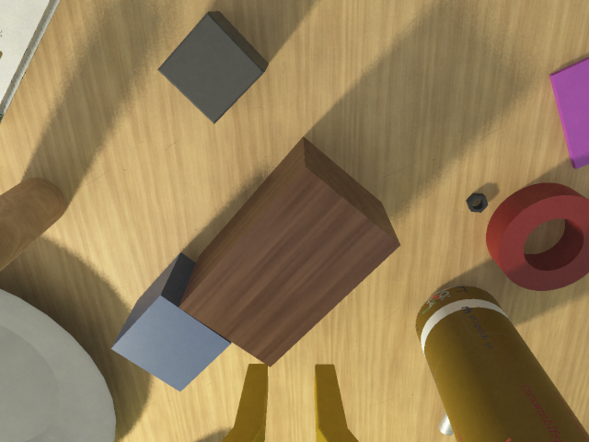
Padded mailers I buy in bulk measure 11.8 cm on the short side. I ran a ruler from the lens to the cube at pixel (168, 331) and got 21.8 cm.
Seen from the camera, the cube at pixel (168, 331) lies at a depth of 21.8 cm.
